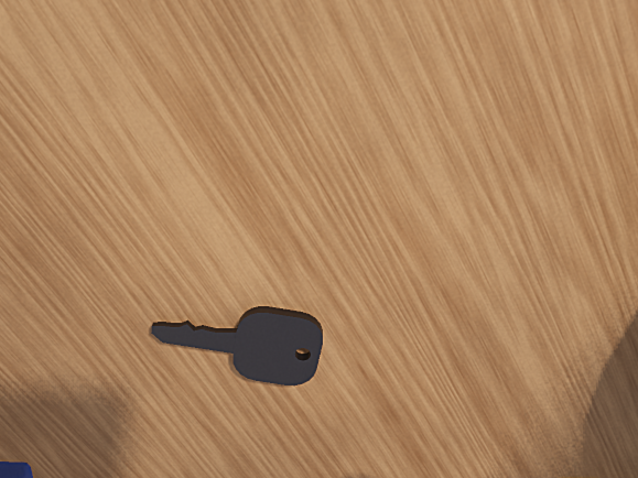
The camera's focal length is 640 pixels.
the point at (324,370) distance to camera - 17 cm
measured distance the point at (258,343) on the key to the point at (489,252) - 6 cm
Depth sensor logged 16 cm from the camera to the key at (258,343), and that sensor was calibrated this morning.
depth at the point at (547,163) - 14 cm
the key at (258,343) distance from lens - 16 cm
